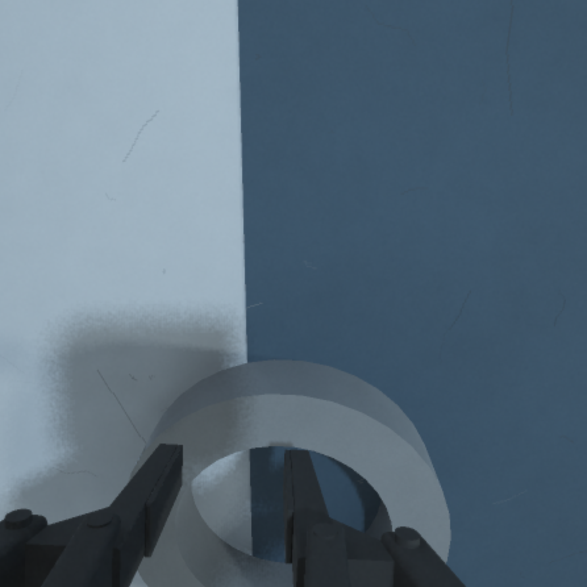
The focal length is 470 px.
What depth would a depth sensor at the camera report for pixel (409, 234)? 152 mm.
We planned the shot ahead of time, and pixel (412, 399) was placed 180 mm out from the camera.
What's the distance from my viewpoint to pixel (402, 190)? 156 mm.
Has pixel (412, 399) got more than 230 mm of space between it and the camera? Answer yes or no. No.
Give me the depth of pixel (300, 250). 163 mm.
